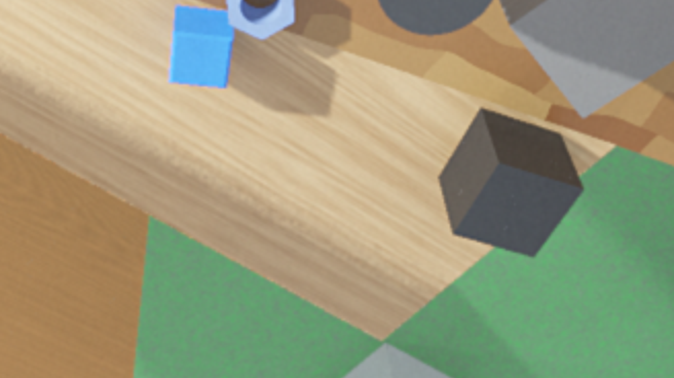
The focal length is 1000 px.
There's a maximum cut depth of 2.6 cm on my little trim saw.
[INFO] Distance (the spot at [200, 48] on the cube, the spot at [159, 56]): 3.7 cm
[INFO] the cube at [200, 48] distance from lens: 39.3 cm
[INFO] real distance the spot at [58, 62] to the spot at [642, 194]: 144.5 cm
